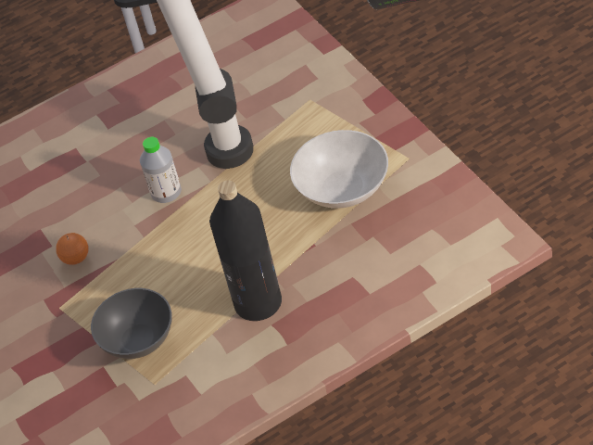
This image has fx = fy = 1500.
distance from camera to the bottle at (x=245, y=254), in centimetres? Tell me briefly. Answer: 253 centimeters.
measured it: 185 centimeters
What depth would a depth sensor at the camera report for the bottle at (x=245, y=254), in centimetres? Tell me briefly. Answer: It's 185 centimeters away.
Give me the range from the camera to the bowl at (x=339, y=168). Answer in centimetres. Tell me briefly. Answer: 210 centimeters.
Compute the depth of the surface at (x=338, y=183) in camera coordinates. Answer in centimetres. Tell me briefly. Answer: 208 centimeters.
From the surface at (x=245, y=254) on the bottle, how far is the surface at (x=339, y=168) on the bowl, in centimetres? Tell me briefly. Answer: Straight line: 30 centimeters.
